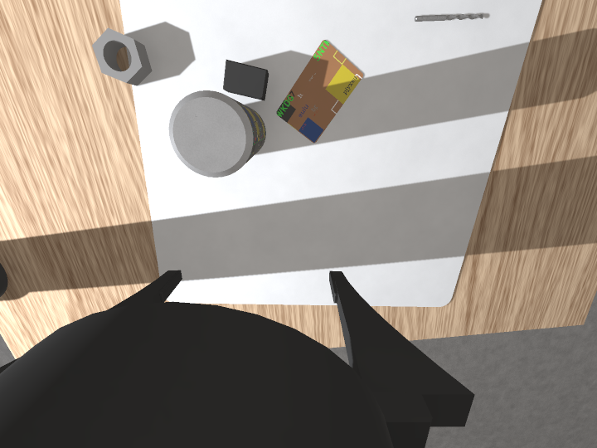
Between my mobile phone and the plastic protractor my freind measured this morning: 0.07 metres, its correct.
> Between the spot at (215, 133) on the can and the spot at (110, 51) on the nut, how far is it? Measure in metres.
Around 0.19 metres, point to point.
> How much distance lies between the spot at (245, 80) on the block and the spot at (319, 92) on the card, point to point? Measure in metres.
Just about 0.08 metres.
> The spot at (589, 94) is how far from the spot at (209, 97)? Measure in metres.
I get 0.41 metres.
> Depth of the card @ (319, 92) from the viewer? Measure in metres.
It's about 0.28 metres away.
